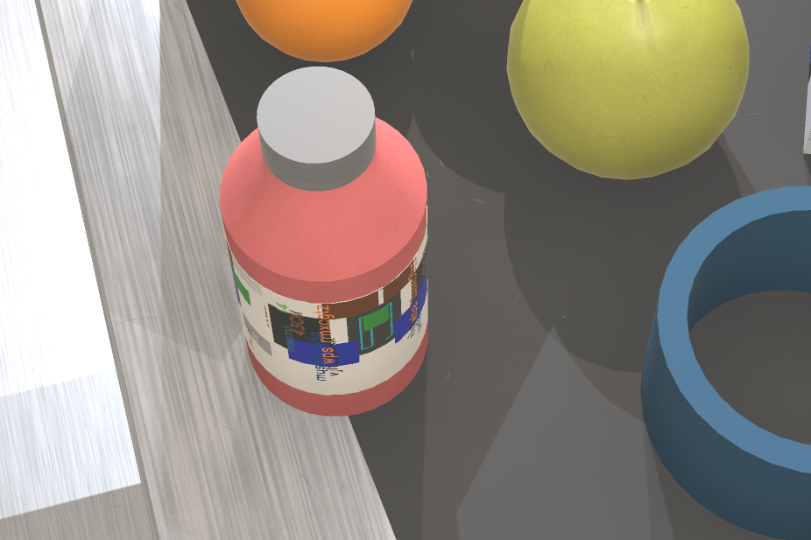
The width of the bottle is 5.4 centimeters.
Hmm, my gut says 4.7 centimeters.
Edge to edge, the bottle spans 5.4 centimeters.
